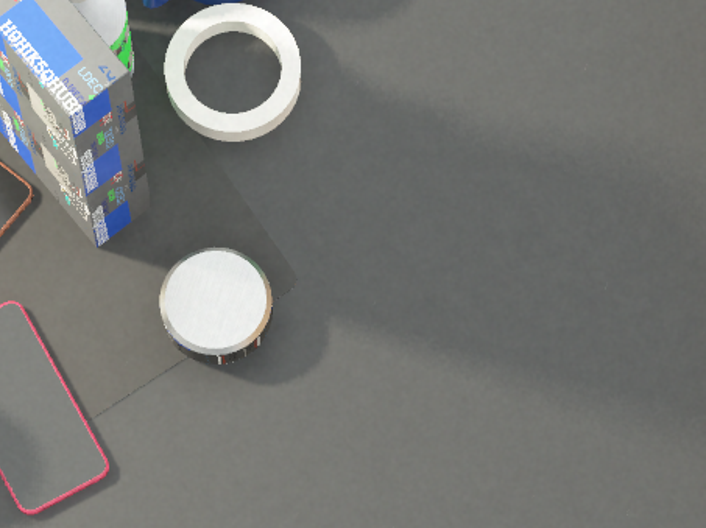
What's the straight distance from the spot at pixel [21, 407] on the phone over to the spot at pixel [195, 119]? 0.26 m
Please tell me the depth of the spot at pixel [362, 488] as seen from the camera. 3.18 m
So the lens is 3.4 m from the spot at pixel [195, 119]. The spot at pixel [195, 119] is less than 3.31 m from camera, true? No
